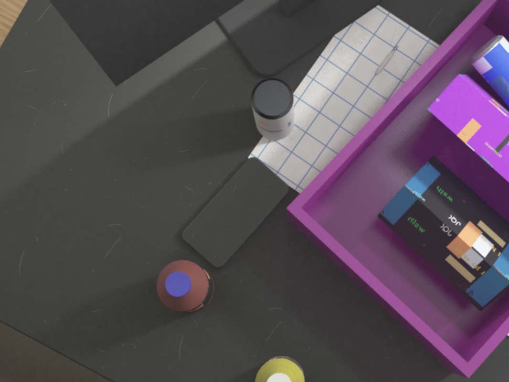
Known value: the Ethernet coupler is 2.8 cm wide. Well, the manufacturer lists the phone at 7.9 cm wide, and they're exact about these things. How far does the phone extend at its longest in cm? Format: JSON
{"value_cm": 16.5}
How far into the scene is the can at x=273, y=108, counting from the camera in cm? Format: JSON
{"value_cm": 125.5}
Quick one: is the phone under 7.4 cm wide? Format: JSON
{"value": false}
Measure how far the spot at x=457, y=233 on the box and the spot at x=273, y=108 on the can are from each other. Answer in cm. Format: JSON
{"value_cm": 30.5}
